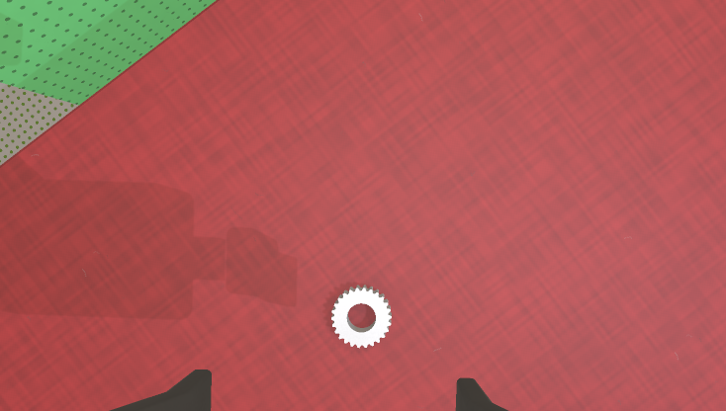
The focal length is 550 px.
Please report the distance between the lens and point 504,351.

276 millimetres.

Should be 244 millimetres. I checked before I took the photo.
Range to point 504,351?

244 millimetres.

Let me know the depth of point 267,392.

249 millimetres.

